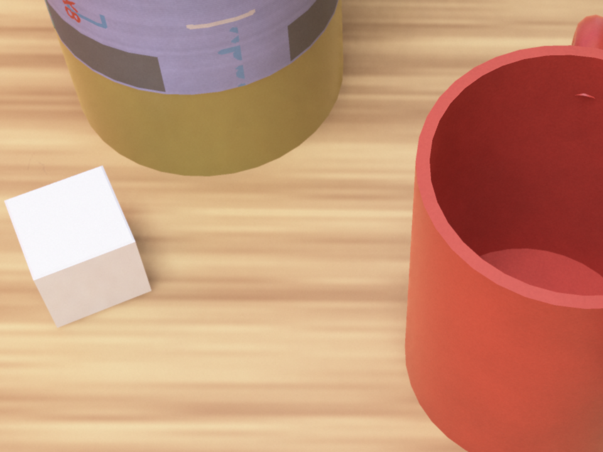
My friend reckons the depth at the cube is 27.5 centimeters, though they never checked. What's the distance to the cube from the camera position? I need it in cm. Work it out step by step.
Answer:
Real size ≈ 2.8 cm
Endpoints: (27, 265), (129, 227)
Size in pixels = √((129 - 27)² + (265 - 227)²) = 109 px
Focal length ≈ 1120 px
Depth = focal length · real size / size in pixels = 1120 · 2.8 / 109 = 28.8 cm
